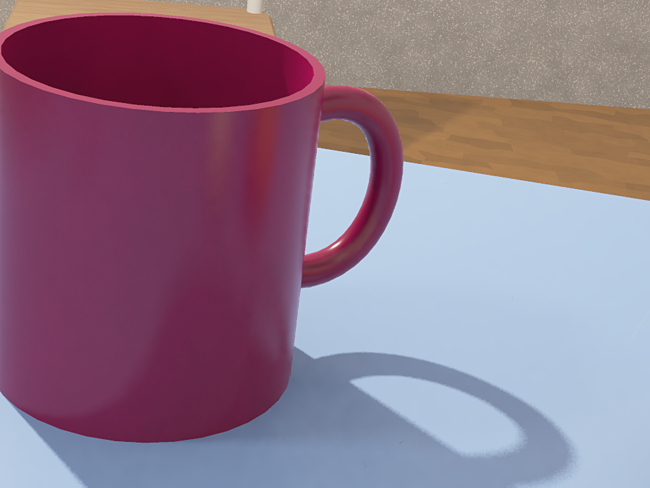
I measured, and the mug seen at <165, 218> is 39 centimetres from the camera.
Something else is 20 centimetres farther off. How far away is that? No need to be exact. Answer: 59 centimetres
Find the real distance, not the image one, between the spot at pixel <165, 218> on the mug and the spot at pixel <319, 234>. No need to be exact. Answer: ~22 centimetres
